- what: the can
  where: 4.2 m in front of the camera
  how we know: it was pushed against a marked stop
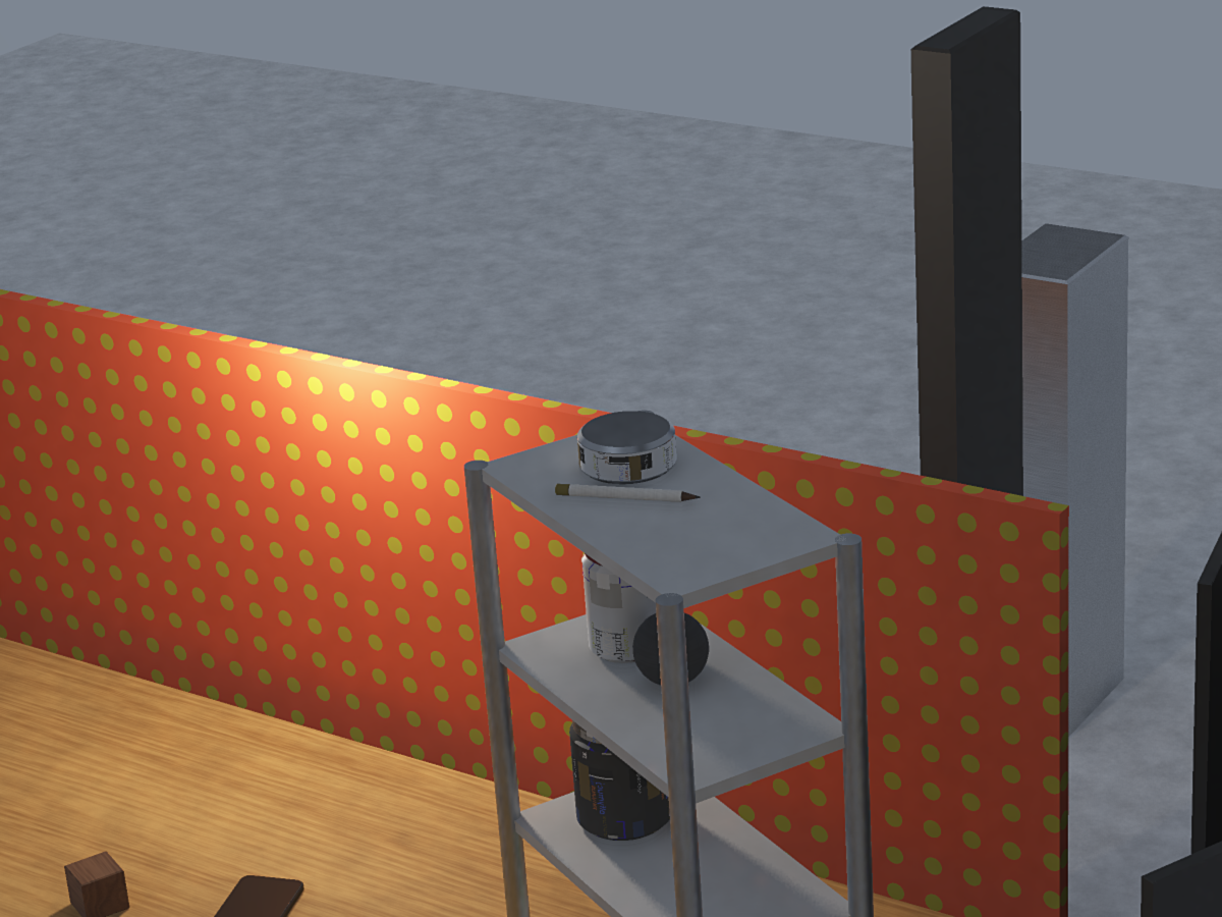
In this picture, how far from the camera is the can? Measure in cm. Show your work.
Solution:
Depth = 420.0 cm, as given
No estimate is needed, so the answer is 420.0 cm.
